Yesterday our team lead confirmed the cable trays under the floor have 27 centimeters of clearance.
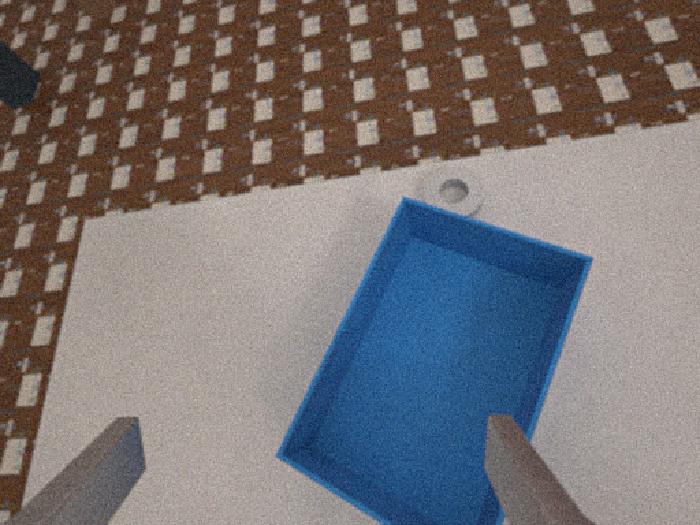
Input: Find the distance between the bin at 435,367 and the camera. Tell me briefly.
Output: That's 39.9 centimeters.
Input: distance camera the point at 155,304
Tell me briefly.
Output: About 49.6 centimeters.
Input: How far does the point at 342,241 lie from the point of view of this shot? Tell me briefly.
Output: Approximately 47.4 centimeters.
